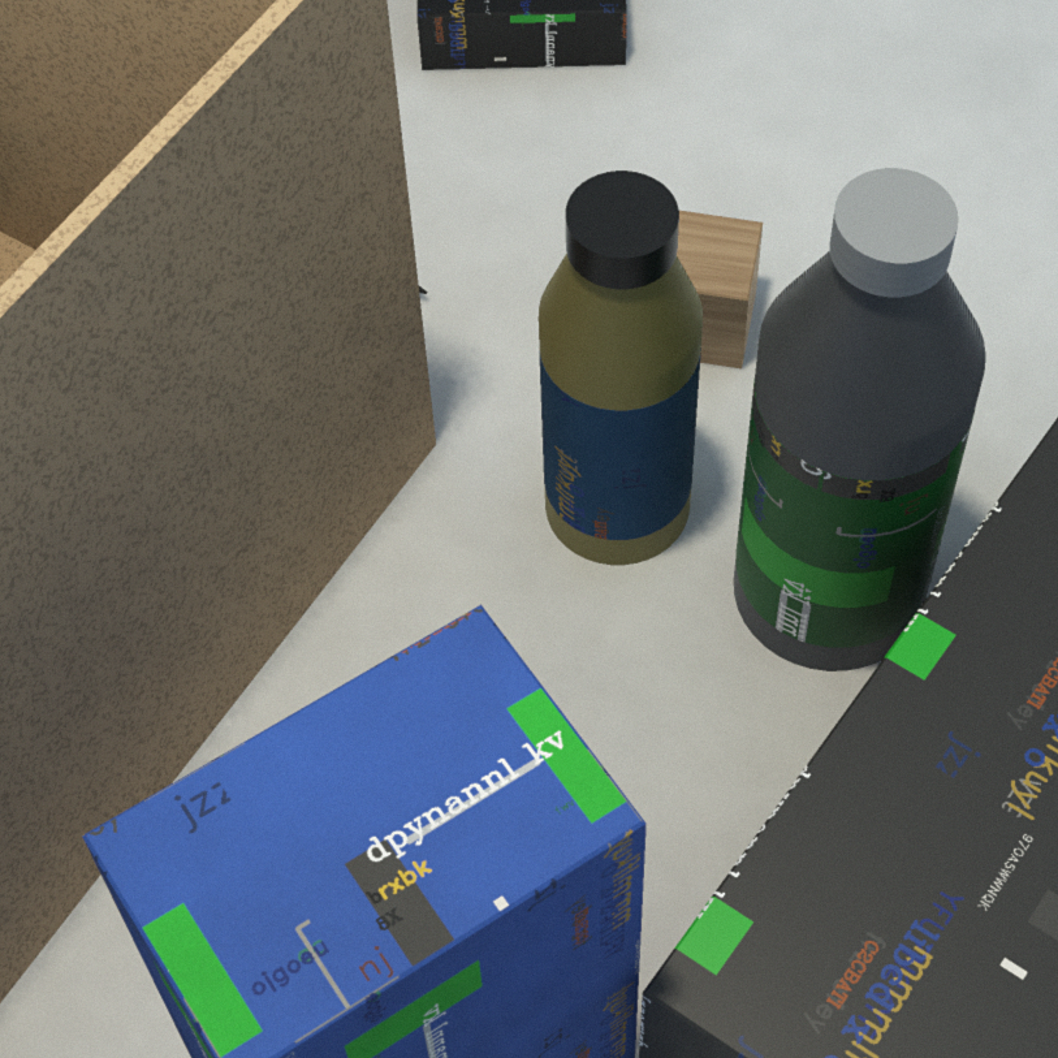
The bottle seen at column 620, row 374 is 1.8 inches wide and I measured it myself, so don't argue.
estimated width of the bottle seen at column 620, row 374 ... 1.8 inches
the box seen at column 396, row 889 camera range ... 17.6 inches
